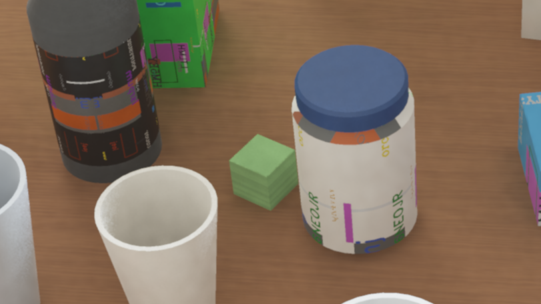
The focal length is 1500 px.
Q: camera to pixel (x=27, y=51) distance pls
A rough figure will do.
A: 1.09 meters.
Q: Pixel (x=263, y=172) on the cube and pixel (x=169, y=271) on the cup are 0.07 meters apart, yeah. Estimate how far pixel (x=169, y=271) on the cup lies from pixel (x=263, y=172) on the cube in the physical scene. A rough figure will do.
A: 0.07 meters.
